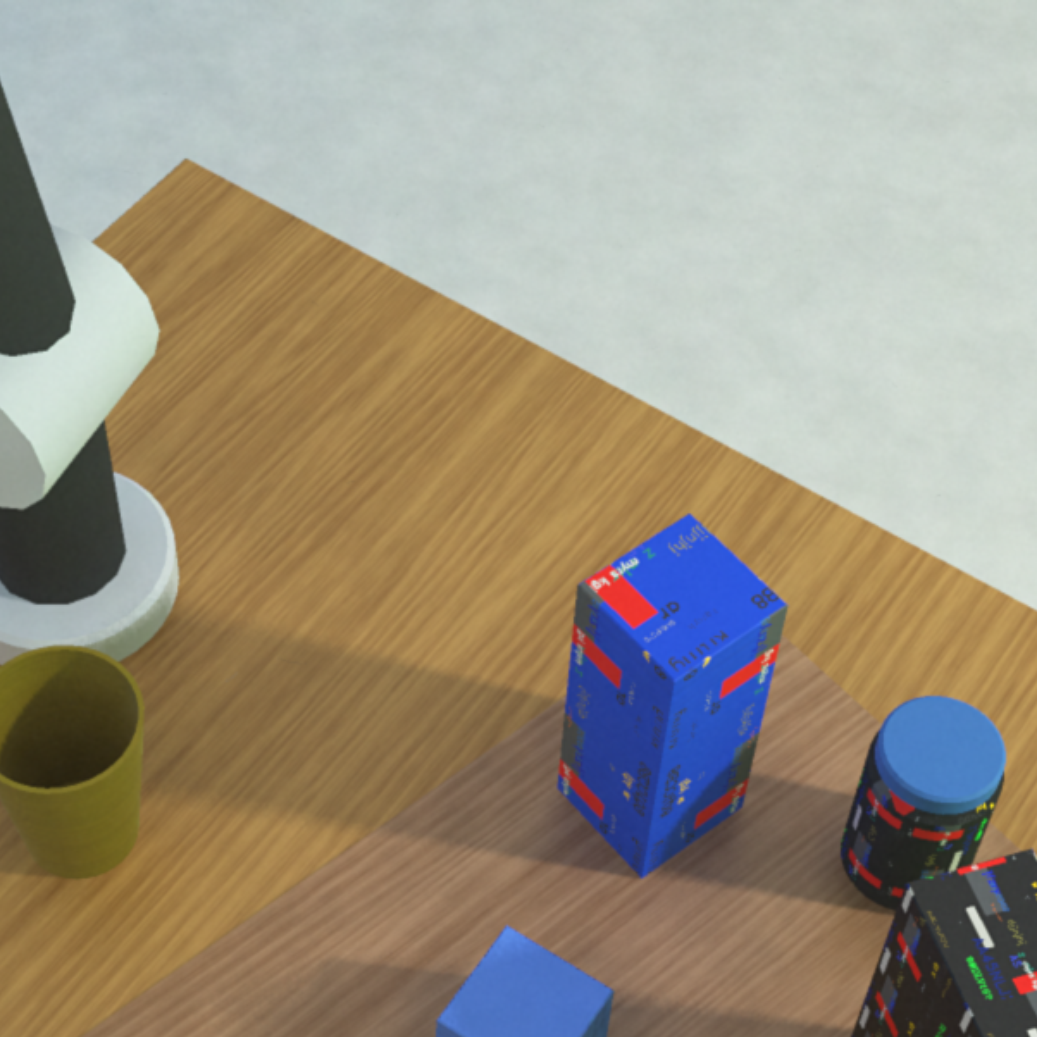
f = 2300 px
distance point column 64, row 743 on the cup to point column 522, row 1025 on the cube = 11.9 in
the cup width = 3.5 in
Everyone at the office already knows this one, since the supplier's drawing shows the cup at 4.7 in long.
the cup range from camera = 47.5 in
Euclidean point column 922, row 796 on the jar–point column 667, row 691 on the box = 5.6 in
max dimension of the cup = 4.7 in
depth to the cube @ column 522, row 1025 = 42.5 in
